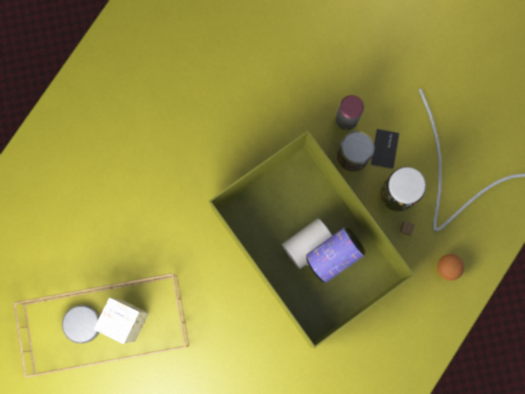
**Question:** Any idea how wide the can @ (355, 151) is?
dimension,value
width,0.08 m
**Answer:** 0.08 m.

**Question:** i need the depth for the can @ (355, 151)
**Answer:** 2.33 m.

